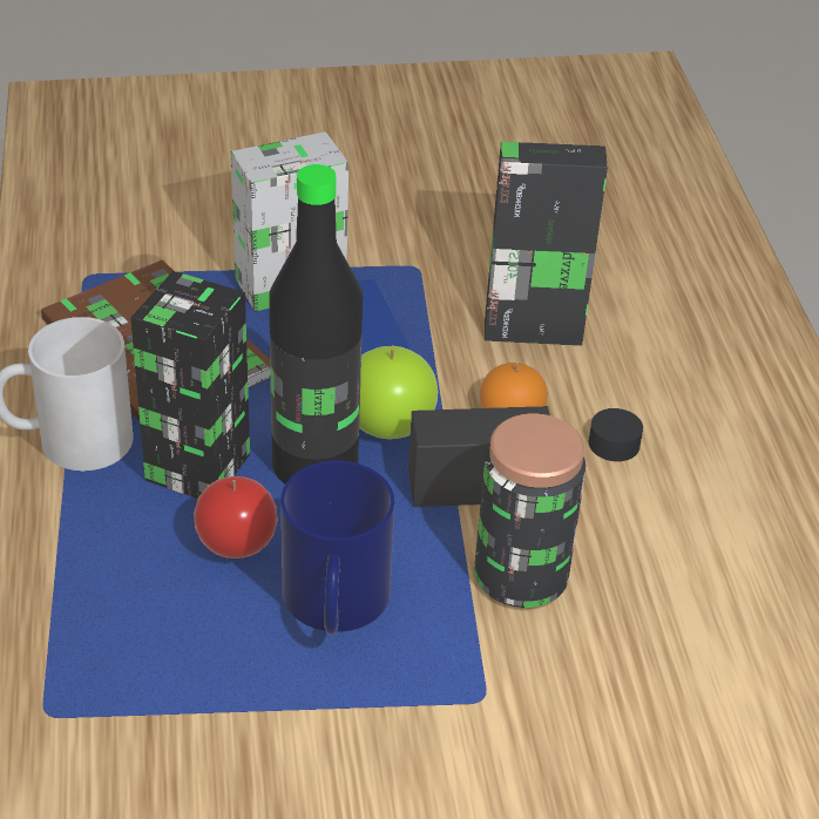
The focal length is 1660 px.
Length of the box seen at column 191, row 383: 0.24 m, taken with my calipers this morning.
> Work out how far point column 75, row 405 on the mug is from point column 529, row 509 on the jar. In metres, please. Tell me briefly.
Straight line: 0.49 m.
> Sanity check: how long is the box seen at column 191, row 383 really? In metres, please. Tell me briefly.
Using the given value, 0.24 m.
